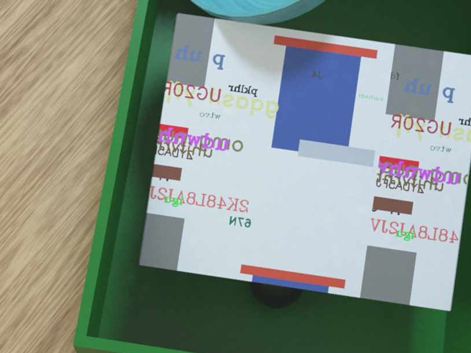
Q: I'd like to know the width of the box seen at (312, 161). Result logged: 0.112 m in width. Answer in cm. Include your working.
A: Physical size: about 11.2 cm (from the question)
No estimate is needed, so the answer is 11.2 cm.
